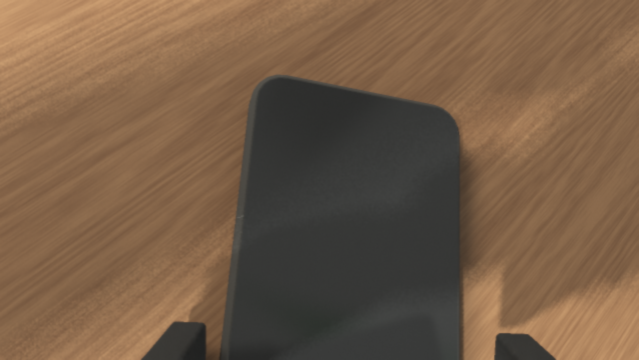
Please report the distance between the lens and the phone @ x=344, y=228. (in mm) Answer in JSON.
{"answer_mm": 135}
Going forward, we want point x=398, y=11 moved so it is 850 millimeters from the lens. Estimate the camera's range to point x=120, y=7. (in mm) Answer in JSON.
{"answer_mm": 136}
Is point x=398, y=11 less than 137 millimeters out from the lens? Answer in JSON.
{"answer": false}
